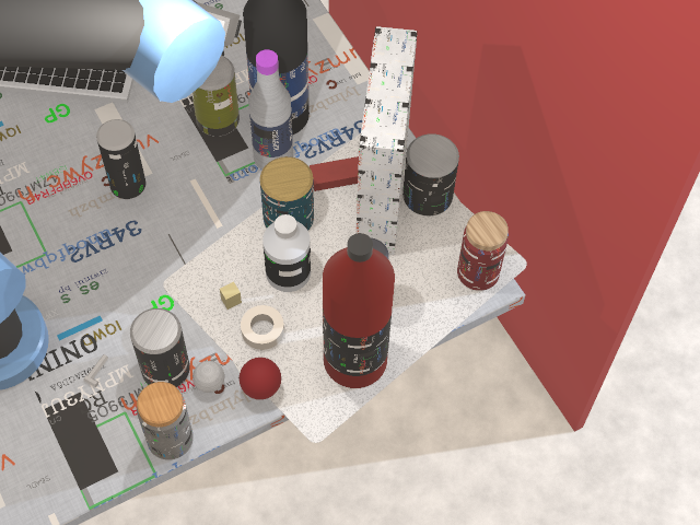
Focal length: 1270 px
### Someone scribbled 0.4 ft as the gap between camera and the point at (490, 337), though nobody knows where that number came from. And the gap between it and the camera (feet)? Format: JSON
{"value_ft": 8.6}

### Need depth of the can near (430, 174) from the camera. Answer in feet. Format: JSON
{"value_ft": 5.8}

